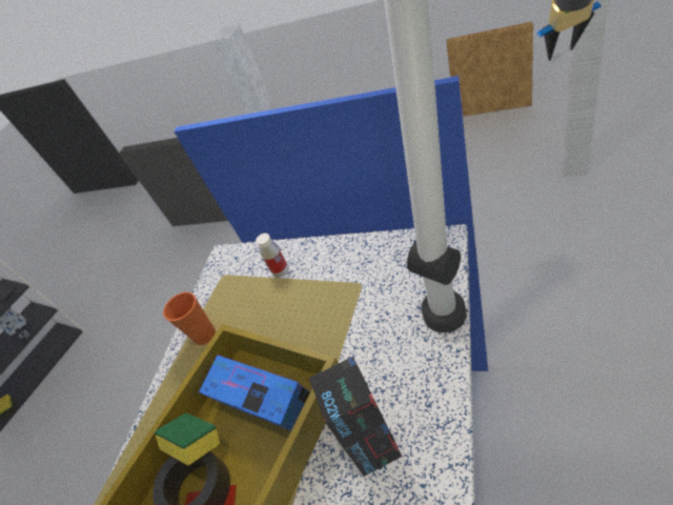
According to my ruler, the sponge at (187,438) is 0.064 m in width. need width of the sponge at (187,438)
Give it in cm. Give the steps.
Real span = 6.4 cm (given)
No estimate is needed, so the answer is 6.4 cm.
